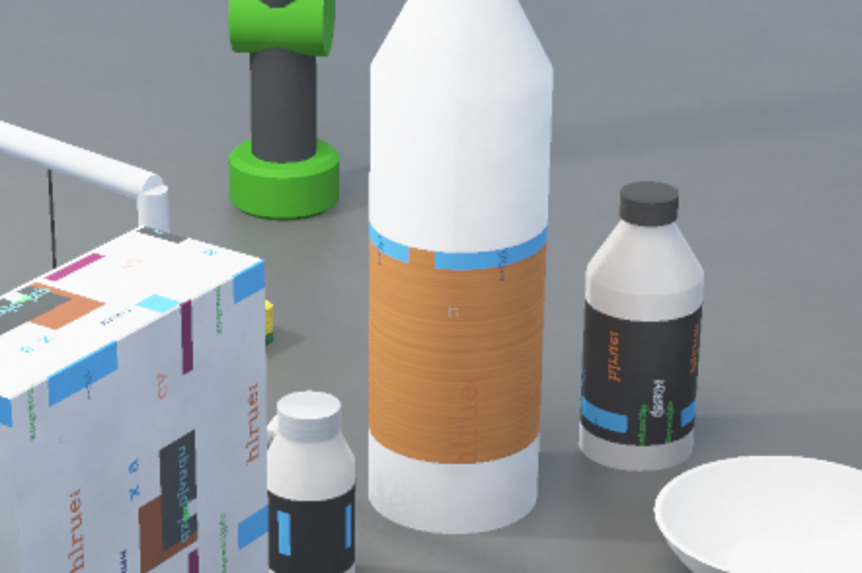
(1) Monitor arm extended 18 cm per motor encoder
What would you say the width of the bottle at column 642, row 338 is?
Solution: approximately 5.9 cm
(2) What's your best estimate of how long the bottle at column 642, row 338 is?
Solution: approximately 15.3 cm
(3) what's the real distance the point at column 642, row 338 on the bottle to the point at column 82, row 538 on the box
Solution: approximately 42.6 cm
